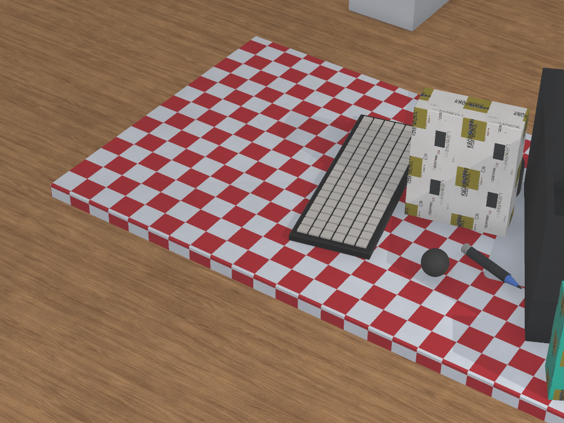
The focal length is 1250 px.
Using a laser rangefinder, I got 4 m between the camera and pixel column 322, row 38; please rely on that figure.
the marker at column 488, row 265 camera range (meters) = 2
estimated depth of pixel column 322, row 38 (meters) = 4
